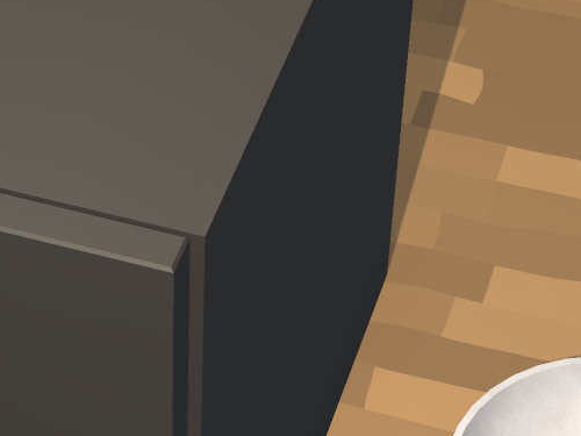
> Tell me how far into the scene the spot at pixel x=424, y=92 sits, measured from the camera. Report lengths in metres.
~1.132 meters
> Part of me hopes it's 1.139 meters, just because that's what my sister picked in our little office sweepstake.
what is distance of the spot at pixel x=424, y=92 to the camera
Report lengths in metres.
~1.132 meters
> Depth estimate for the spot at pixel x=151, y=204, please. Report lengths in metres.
~0.684 meters
